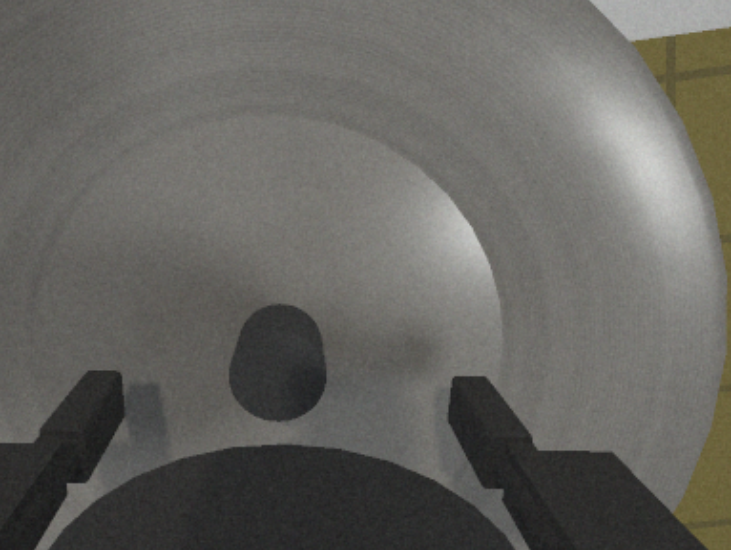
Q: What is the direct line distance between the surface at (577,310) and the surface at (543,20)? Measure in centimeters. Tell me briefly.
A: About 7.3 centimetres, straight-line.
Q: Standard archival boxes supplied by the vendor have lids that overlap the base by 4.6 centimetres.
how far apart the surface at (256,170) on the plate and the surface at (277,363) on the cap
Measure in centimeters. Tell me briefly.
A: ~4.9 centimetres
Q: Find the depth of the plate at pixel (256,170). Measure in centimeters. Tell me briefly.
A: Close to 11 centimetres.
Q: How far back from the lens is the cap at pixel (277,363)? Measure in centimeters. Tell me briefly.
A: It's 10.5 centimetres away.
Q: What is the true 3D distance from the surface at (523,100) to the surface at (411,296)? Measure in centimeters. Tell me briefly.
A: 5.7 centimetres
